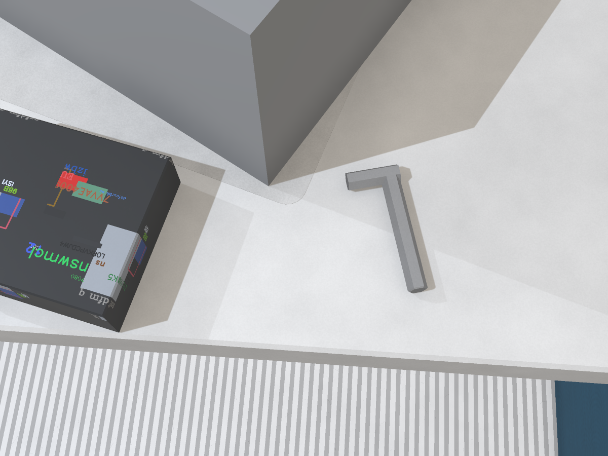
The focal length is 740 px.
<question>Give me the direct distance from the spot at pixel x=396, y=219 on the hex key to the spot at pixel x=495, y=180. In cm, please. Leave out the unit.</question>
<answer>5.5</answer>
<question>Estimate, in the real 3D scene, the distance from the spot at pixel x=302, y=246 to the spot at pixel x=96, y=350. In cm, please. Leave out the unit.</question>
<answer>102.3</answer>
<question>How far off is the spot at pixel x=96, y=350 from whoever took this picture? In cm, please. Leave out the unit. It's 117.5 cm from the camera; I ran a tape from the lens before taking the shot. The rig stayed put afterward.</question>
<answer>117.5</answer>
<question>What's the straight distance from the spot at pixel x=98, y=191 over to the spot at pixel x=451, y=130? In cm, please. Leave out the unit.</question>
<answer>15.7</answer>
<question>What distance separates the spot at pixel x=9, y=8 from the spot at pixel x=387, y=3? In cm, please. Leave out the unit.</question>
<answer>17.2</answer>
